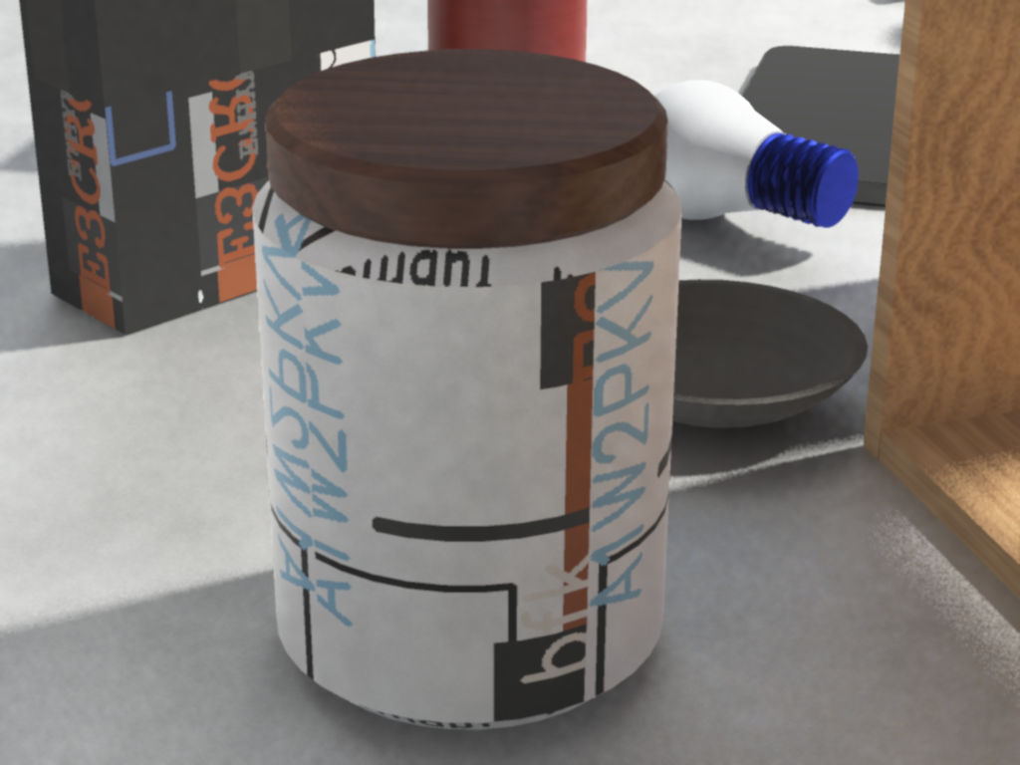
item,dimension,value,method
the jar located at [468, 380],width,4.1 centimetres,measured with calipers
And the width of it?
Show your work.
Actual size ≈ 4.1 cm (from the question)
So the width is 4.1 cm.
